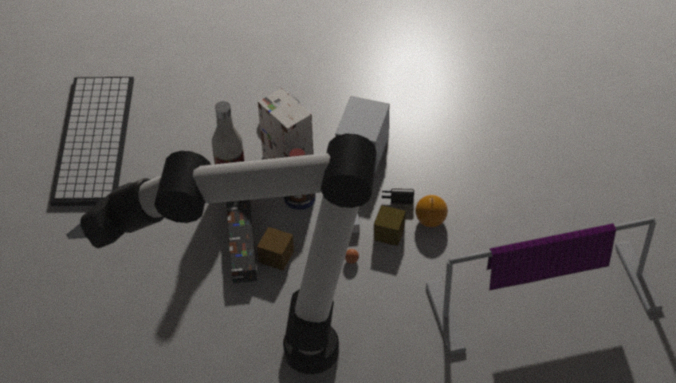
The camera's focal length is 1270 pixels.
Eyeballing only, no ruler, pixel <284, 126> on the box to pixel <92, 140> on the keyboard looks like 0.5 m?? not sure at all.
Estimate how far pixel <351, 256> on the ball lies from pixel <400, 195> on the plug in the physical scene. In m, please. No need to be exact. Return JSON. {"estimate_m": 0.2}
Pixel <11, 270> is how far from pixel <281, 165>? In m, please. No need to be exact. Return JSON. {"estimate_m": 0.8}
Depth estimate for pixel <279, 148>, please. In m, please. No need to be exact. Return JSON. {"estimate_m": 2.5}
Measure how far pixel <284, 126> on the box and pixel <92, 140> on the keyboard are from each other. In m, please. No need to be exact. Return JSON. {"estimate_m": 0.4}
